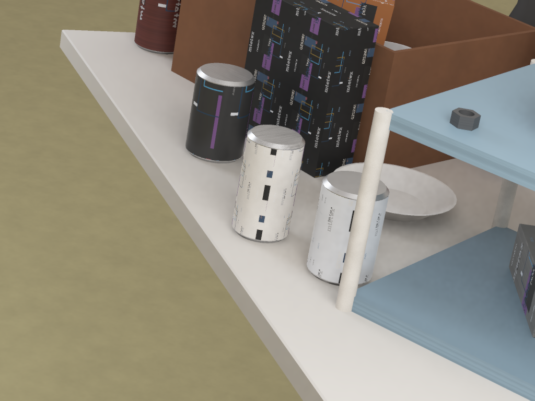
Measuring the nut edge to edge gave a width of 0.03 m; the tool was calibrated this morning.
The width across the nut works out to 0.03 m.
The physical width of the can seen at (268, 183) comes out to 0.07 m.
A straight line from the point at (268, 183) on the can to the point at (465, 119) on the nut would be 0.29 m long.
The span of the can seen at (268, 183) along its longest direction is 0.14 m.
